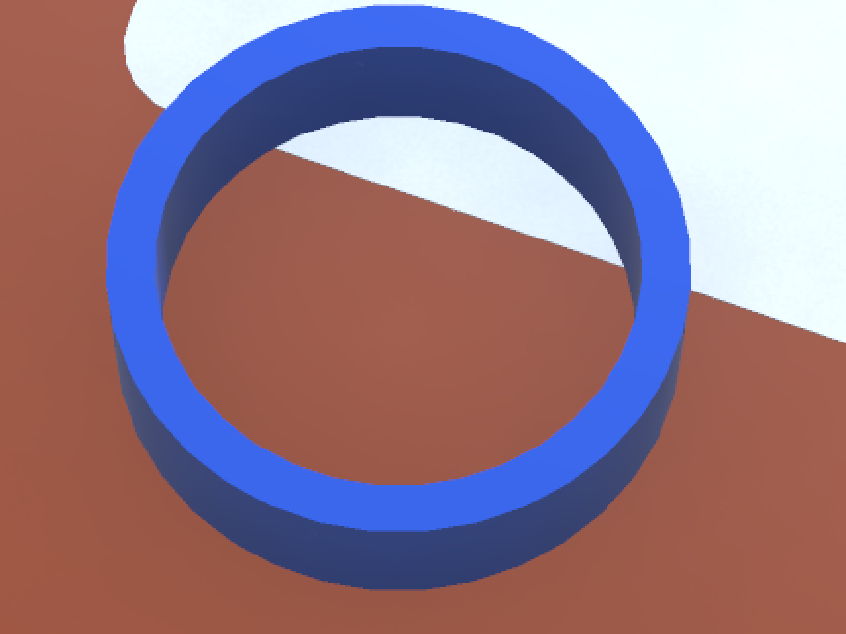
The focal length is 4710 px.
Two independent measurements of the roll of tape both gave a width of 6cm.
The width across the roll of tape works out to 6cm.
